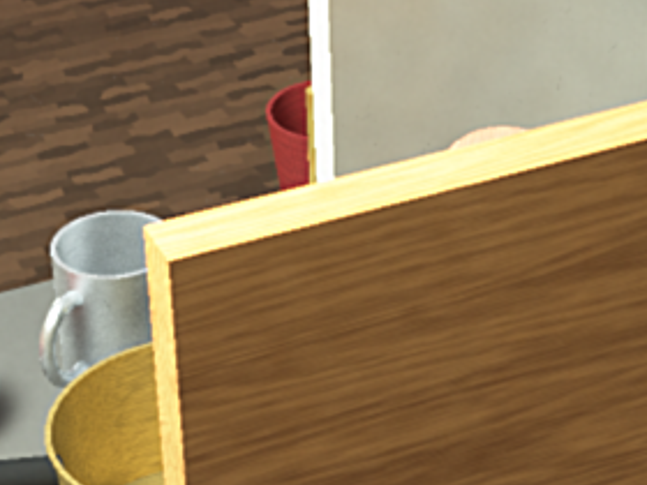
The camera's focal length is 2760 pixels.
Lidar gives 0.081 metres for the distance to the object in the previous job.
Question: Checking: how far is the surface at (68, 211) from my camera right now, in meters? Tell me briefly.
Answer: Around 3.3 metres.

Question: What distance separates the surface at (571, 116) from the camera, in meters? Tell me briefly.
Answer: Its depth is about 1.78 metres.

